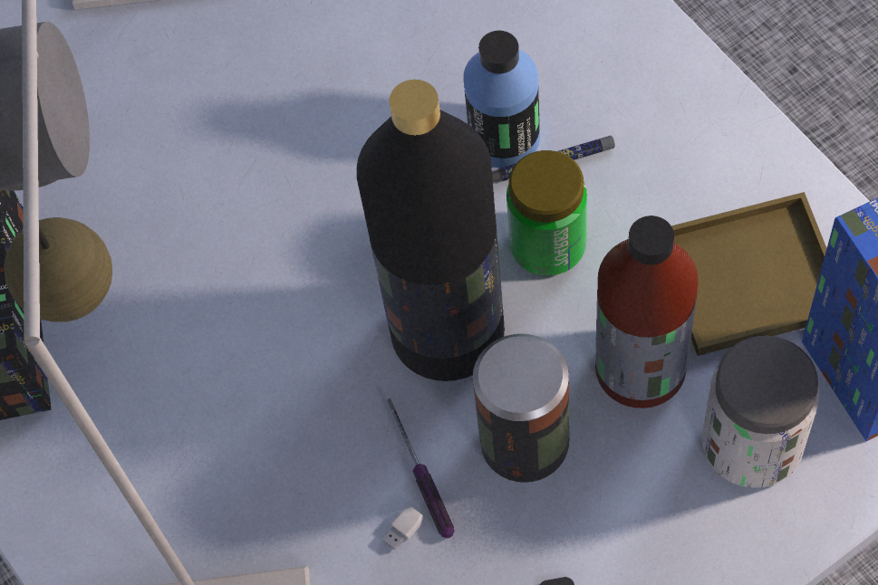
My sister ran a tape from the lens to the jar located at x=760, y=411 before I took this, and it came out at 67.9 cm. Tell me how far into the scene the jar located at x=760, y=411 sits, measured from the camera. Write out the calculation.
Depth ≈ 67.9 cm, as given
So the depth is 67.9 cm.
